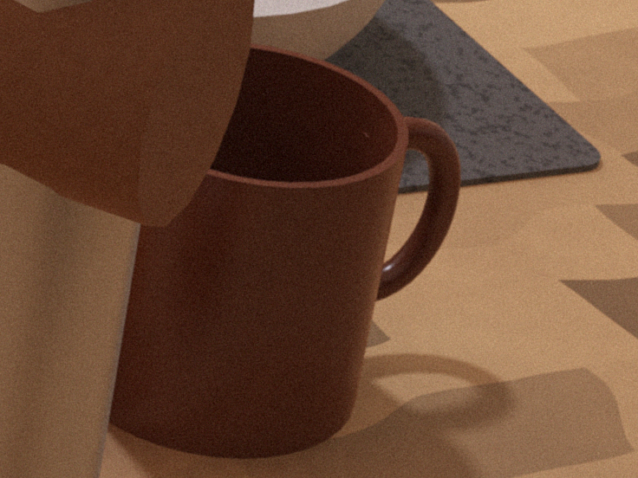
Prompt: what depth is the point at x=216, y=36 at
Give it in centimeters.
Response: approximately 82.3 cm

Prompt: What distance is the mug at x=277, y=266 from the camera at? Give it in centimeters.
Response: approximately 98.4 cm

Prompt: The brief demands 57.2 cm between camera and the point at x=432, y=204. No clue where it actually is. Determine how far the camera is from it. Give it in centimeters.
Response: approximately 106.7 cm

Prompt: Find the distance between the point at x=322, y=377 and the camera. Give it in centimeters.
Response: approximately 101.4 cm

